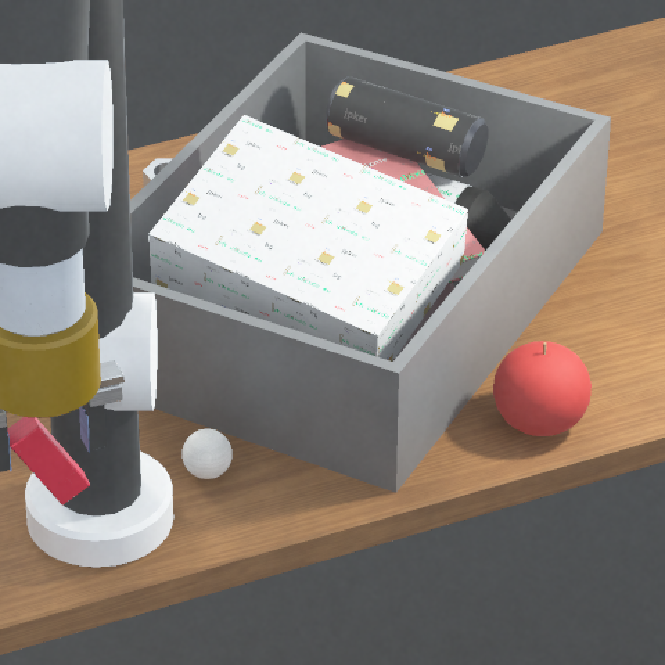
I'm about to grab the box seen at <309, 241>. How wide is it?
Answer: 0.22 m
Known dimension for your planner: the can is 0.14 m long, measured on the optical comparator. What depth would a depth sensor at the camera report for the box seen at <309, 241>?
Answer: 2.29 m
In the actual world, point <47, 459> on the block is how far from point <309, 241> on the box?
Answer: 0.56 m
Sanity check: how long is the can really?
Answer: 0.14 m
